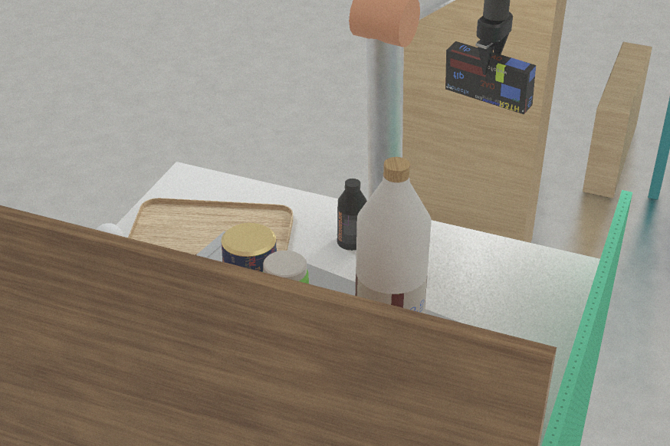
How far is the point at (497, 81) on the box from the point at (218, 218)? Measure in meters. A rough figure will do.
0.6 m
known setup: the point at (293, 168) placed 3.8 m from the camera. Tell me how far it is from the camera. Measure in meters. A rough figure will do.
3.8 m
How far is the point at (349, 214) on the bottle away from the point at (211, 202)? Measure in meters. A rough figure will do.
0.3 m
